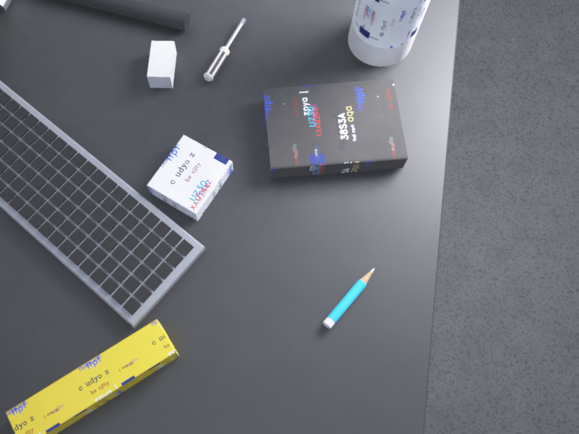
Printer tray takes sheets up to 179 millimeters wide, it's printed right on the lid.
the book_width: 122 millimeters
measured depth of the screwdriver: 816 millimeters
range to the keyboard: 757 millimeters
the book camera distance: 749 millimeters
